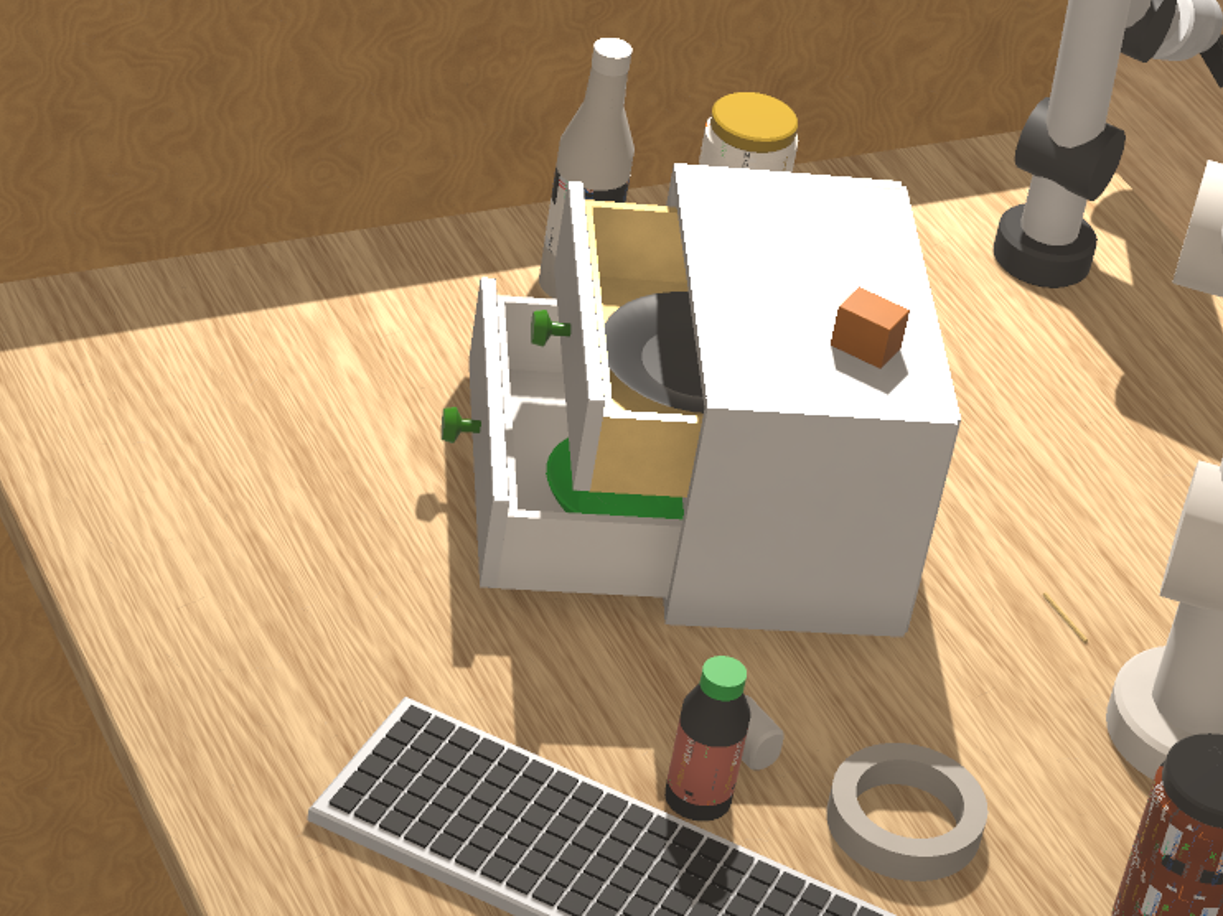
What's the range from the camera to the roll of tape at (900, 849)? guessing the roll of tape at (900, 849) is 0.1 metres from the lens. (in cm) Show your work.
True span ≈ 10.7 cm
Opposite edges: (831, 793), (983, 831)
Span in pixels = √((983 - 831)² + (831 - 793)²) = 157 px
Focal length ≈ 3330 px
Depth = focal length · true span / span in pixels = 3330 · 10.7 / 157 = 226.9 cm
